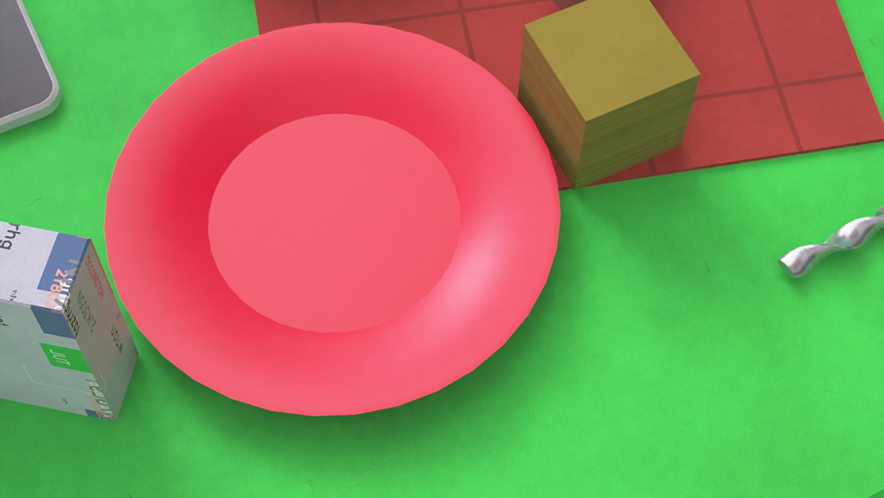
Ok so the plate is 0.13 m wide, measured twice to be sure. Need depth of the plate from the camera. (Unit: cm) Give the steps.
True size = 13.0 cm (your figure)
Edges: (104, 227), (559, 210)
Size in pixels = sqrt((559 - 104)^2 + (227 - 210)^2) = 455 px
Focal length: about 1460 px
Depth = focal length * true size / size in pixels = 1460 * 13.0 / 455 = 41.7 cm
